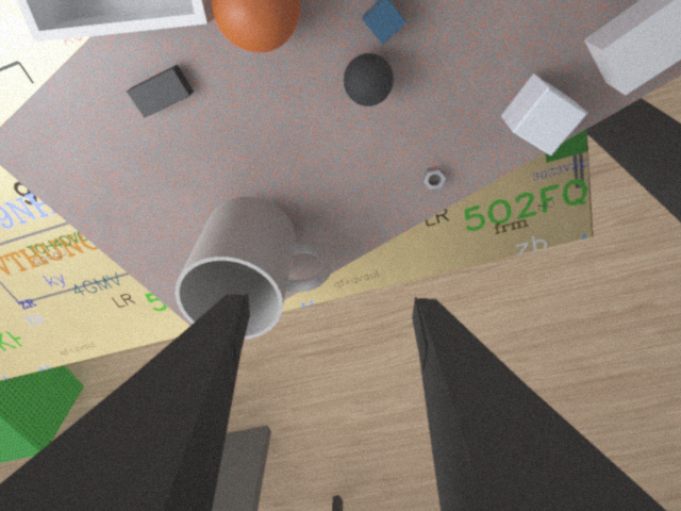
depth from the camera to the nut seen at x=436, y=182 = 410 millimetres
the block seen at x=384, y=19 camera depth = 324 millimetres
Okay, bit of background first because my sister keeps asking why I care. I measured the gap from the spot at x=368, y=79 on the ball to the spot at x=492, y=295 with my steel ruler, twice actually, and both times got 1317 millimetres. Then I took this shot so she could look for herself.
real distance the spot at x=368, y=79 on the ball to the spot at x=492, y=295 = 1317 millimetres
